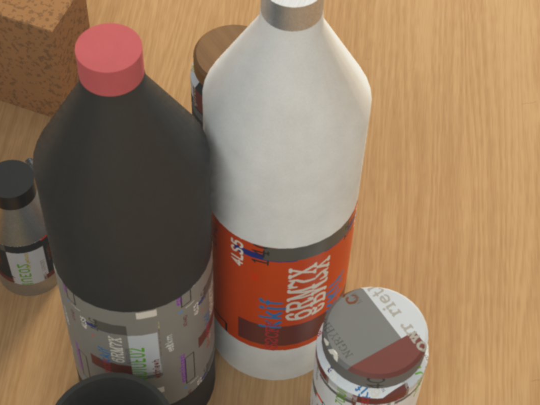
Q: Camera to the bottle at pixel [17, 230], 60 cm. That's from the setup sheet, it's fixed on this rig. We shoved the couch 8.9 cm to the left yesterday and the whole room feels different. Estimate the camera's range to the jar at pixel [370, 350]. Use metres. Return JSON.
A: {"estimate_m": 0.516}
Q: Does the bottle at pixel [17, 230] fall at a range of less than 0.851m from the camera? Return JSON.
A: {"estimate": true}
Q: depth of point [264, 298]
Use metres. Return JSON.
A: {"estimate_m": 0.557}
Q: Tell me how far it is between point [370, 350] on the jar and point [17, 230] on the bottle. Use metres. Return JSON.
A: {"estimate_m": 0.195}
